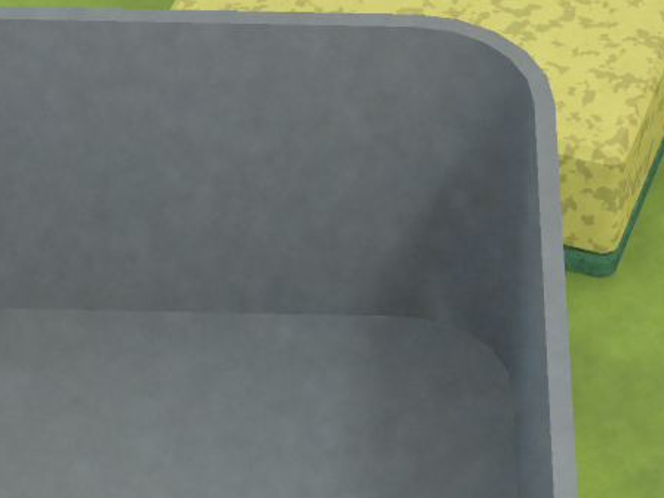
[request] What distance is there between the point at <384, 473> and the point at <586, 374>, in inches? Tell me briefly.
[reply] I get 2 inches.
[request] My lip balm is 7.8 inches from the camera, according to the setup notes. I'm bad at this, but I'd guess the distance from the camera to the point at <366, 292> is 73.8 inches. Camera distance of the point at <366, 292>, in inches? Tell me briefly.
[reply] Roughly 27.5 inches from the viewpoint.
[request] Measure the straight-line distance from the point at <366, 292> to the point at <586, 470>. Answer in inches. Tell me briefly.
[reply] Roughly 2.3 inches in a straight line.
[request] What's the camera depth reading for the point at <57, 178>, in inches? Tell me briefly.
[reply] The depth is 26.7 inches.
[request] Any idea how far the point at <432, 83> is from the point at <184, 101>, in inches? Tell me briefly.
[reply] My estimate is 1.9 inches.
